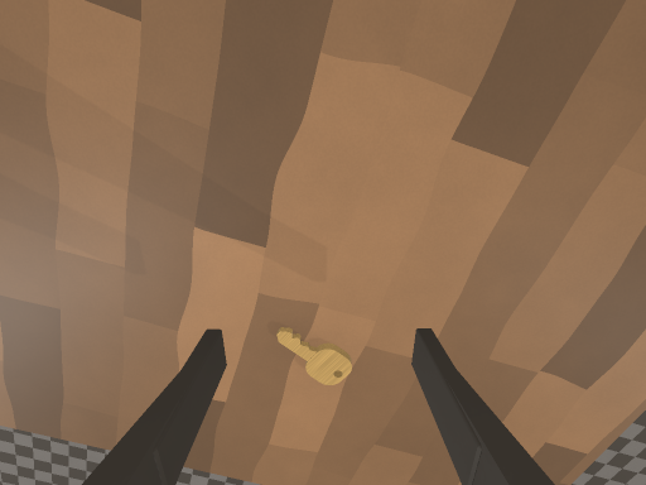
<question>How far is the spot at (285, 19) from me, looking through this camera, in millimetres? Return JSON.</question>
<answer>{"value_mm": 81}</answer>
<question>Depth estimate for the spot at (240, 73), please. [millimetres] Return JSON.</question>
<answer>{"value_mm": 86}</answer>
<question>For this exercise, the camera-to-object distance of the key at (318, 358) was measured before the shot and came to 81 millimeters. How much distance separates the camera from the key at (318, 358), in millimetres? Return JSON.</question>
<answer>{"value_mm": 81}</answer>
